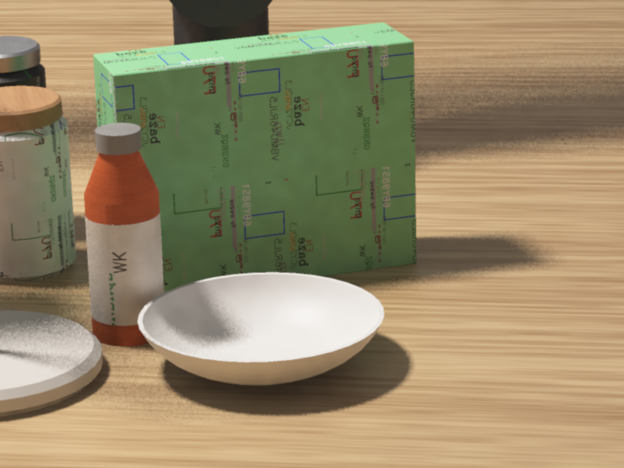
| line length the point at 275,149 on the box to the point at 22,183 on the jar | 0.6 feet |
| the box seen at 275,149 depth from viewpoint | 5.3 feet |
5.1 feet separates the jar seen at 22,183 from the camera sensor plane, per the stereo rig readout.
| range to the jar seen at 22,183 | 5.1 feet |
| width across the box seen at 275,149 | 0.6 feet |
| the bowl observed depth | 4.8 feet |
